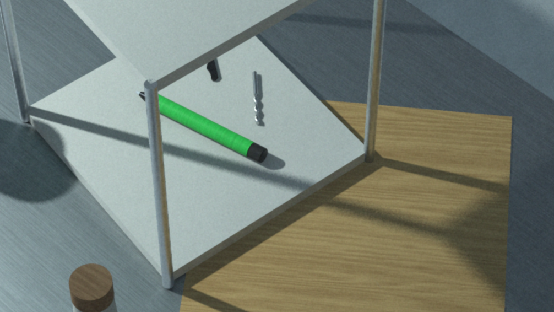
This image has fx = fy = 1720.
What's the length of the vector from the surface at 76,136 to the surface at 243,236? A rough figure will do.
About 18 cm apart.
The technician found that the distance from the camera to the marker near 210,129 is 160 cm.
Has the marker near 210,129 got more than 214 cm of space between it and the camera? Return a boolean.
false
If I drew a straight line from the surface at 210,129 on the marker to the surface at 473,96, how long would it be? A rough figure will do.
I get 26 cm.
